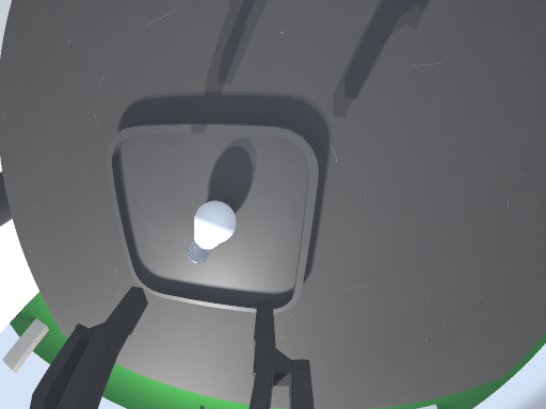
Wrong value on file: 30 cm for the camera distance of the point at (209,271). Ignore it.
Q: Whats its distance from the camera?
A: Roughly 20.3 cm.
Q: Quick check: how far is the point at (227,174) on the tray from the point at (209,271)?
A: Roughly 9 cm.
